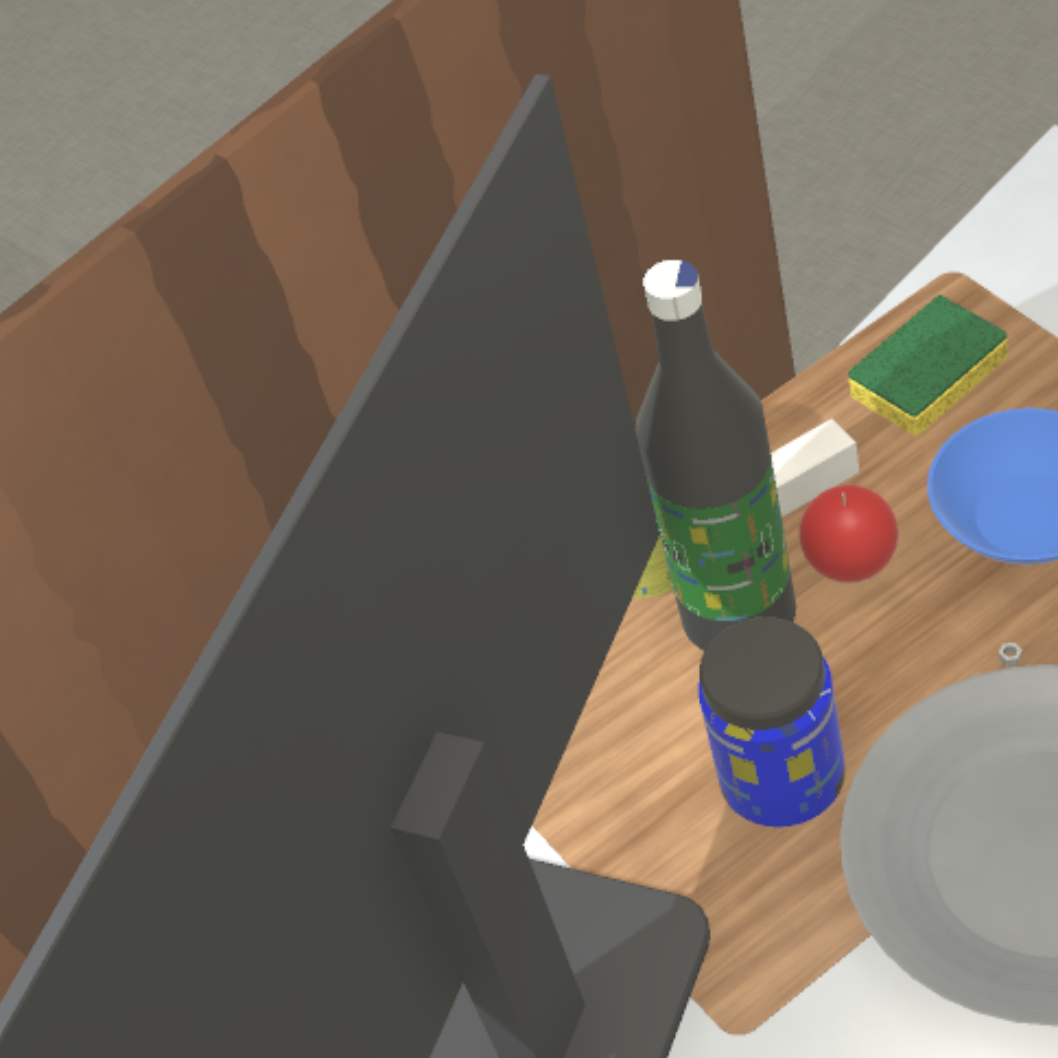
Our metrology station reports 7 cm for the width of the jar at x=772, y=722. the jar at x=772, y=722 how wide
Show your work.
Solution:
Actual span = 7.0 cm (given)
Answer: 7.0 cm
